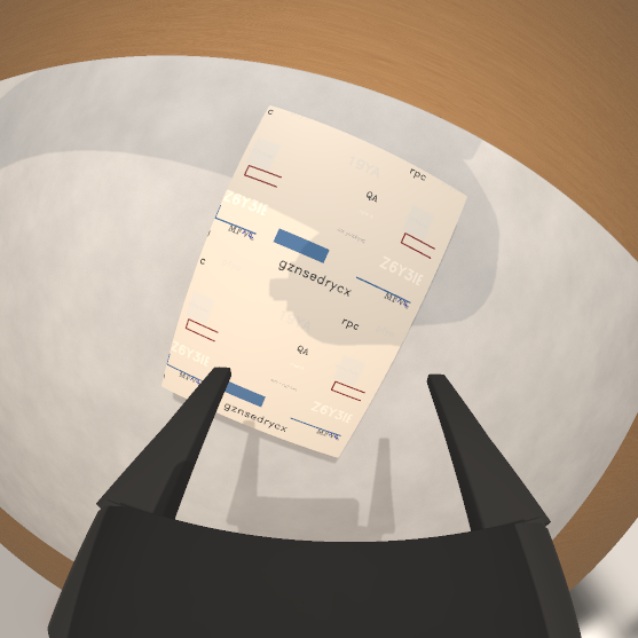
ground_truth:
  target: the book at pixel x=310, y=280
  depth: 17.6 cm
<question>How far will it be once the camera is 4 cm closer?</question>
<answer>13.6 cm</answer>
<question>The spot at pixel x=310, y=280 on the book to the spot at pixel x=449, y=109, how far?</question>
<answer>106.7 cm</answer>
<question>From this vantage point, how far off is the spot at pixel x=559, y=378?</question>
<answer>22.2 cm</answer>
